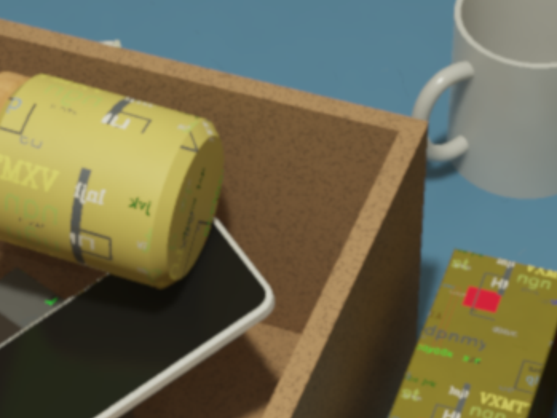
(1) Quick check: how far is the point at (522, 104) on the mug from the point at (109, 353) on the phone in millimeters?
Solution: ~287 millimetres
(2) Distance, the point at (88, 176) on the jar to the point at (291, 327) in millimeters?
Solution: About 207 millimetres apart.
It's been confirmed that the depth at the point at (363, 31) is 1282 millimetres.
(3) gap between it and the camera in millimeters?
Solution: The depth is 1282 millimetres.
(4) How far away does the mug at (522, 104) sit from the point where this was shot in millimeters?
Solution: The camera is 1127 millimetres from the mug at (522, 104).
